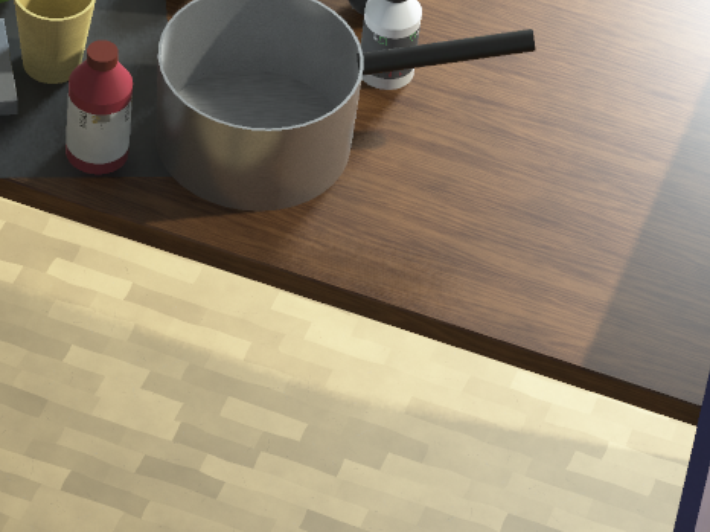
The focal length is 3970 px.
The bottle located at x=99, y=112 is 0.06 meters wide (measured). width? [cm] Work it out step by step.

Actual size ~ 6.0 cm (your figure)
No estimate is needed, so the answer is 6.0 cm.
